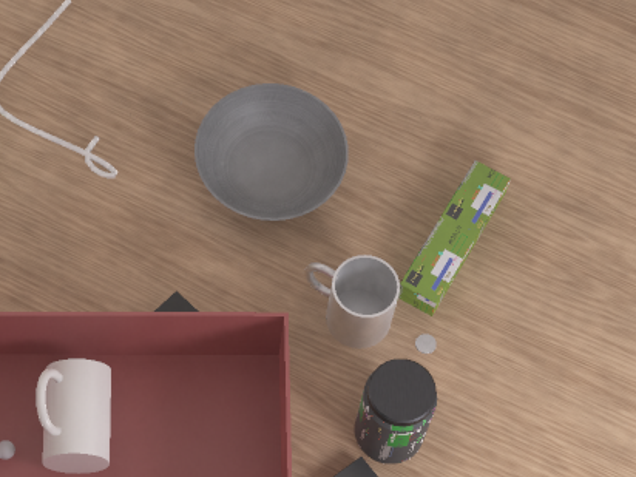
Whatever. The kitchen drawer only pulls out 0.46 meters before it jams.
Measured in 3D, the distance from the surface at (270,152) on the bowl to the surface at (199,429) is 0.36 meters.
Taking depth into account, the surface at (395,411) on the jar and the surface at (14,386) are 0.44 meters apart.
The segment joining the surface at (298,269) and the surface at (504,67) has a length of 0.37 meters.
